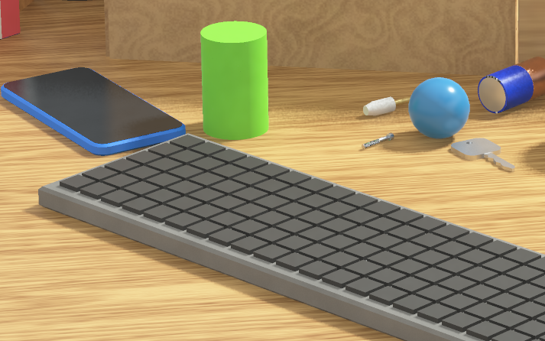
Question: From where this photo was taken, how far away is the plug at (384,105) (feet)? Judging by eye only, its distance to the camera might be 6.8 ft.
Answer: 8.5

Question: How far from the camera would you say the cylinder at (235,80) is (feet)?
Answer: 8.4

